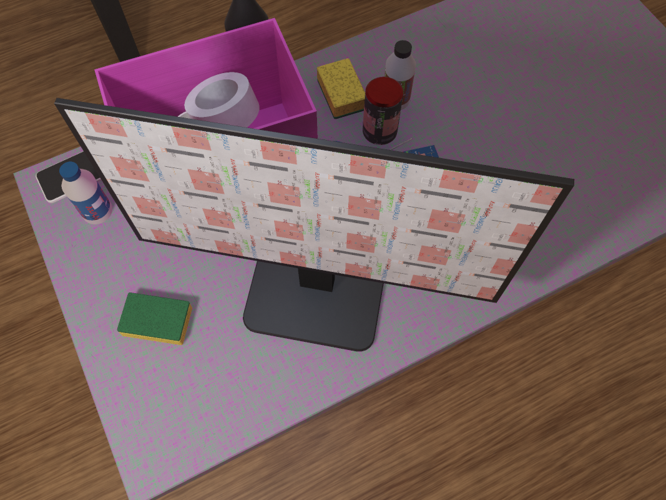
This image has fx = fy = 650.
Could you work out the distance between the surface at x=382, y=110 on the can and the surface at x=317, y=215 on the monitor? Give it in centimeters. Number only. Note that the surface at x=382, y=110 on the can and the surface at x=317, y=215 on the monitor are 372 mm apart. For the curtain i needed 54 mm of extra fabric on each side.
37.2
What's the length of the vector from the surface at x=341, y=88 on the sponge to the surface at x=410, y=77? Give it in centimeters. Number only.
13.4
